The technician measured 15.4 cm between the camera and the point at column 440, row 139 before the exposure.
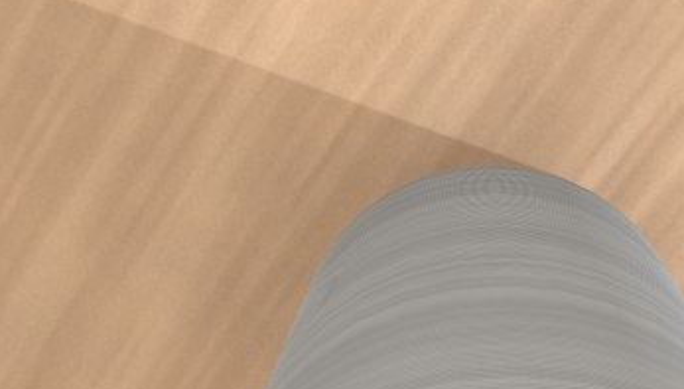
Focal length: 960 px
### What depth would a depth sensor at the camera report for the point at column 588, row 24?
Depth: 14.7 cm.

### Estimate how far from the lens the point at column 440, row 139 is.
15.4 cm from the camera.

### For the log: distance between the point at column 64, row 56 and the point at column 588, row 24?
Straight line: 8.3 cm.

